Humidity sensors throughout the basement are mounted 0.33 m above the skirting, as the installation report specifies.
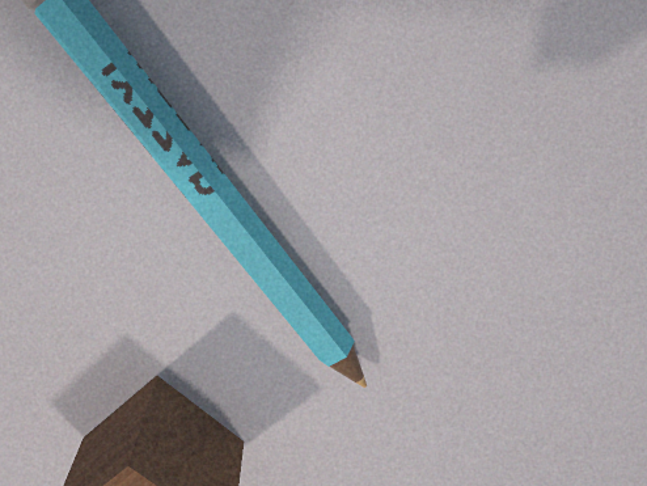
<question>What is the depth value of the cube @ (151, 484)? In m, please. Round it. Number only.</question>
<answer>0.14</answer>
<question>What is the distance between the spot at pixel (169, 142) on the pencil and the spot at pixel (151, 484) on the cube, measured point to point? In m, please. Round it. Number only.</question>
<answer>0.07</answer>
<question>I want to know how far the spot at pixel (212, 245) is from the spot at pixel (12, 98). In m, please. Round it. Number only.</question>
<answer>0.05</answer>
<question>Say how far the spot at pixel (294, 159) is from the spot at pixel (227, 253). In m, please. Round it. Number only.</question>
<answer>0.03</answer>
